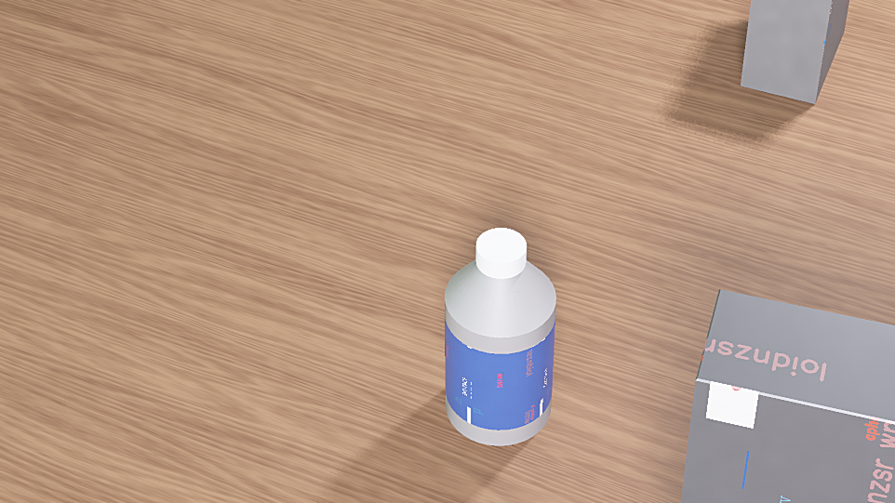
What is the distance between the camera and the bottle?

I'd estimate 41.9 inches.

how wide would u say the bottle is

2.6 inches or so.

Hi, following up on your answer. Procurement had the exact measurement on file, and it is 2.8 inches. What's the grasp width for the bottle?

According to the information above, 2.8 inches.

